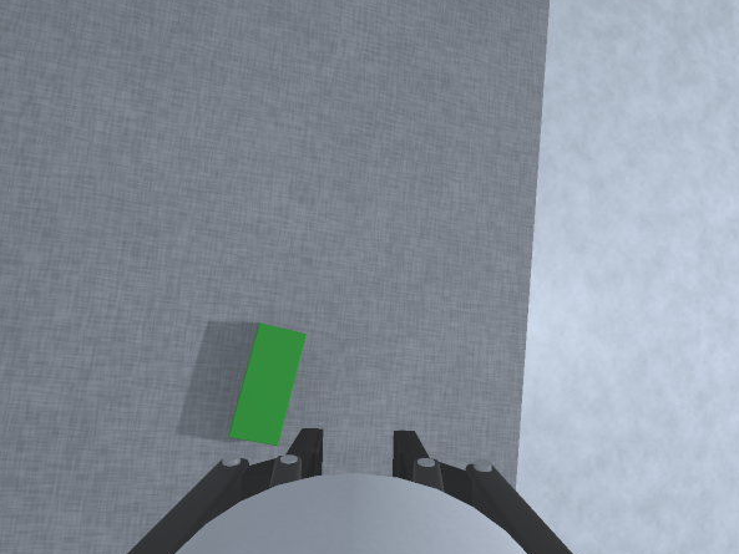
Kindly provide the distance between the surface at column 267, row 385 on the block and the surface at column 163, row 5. Just about 24.9 cm.
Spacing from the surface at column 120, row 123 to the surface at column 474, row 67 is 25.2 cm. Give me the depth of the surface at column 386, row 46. The camera is 34.9 cm from the surface at column 386, row 46.
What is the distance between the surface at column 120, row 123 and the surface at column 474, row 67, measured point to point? The answer is 25.2 cm.
